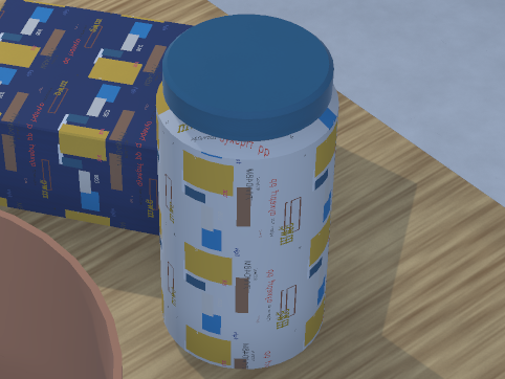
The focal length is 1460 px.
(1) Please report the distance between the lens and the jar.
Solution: 57.9 centimeters
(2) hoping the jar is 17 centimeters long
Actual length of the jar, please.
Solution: 15.9 centimeters
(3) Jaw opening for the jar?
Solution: 7.3 centimeters
